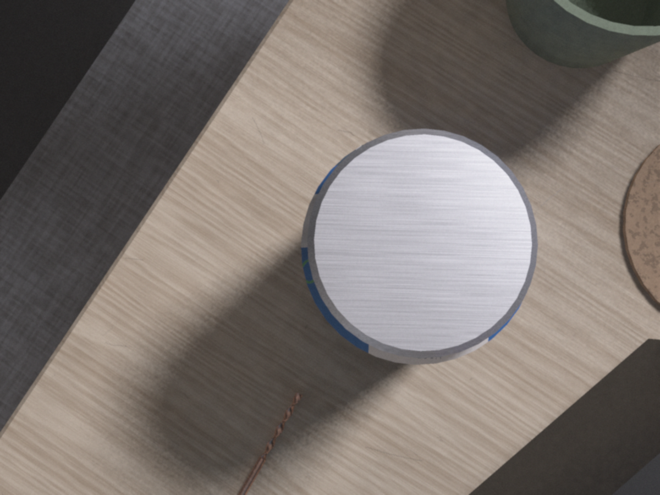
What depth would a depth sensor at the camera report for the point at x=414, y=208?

10.2 in.

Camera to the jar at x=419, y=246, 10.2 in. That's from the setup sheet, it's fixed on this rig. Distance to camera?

10.2 in.

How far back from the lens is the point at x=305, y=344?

15.5 in.

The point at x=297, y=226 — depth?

15.6 in.

